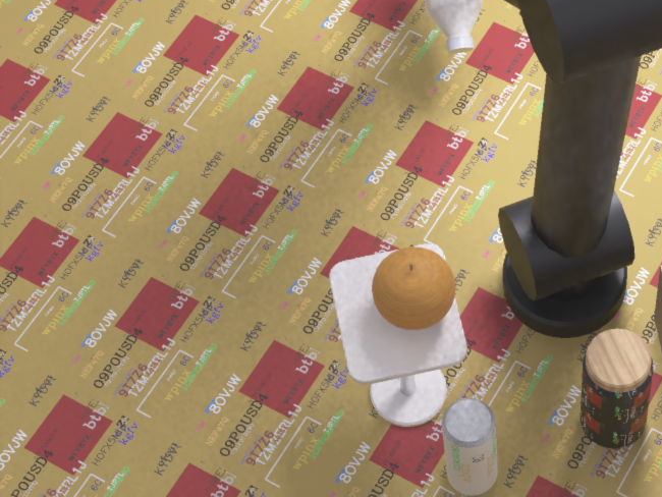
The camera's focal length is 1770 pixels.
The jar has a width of 0.2 feet.
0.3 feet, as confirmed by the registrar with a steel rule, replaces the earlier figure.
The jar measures 0.3 feet across.
